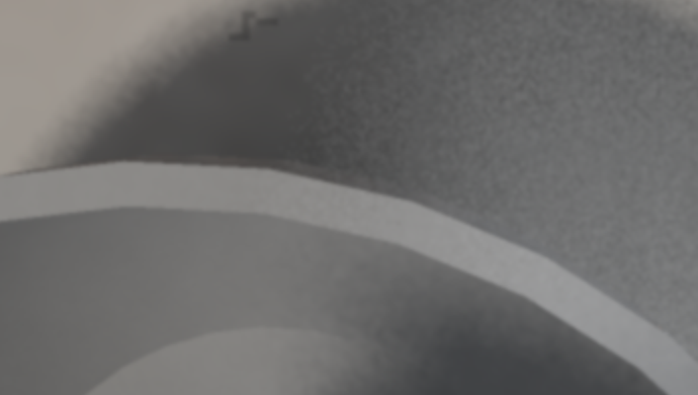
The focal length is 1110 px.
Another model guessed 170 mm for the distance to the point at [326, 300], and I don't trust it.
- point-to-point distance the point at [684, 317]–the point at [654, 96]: 24 mm.
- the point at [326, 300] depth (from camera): 112 mm.
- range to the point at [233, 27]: 115 mm.
